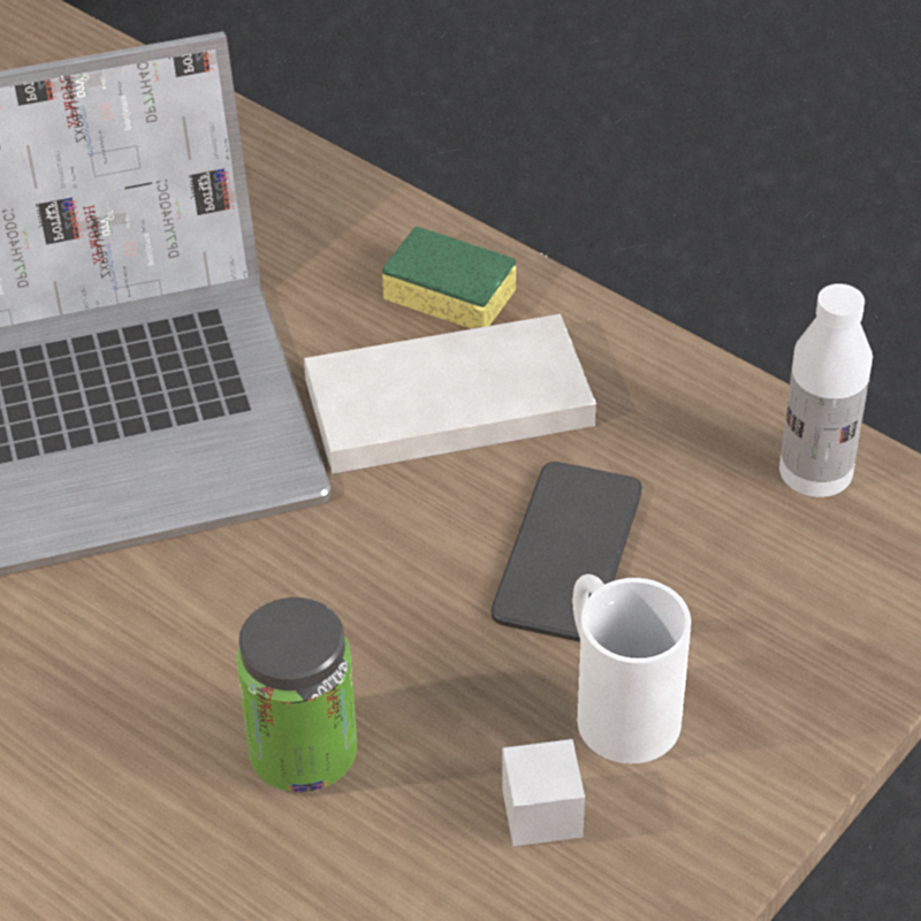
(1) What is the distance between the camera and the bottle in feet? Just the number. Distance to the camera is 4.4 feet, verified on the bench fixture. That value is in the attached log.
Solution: 4.4
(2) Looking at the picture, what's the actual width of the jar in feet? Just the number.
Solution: 0.2
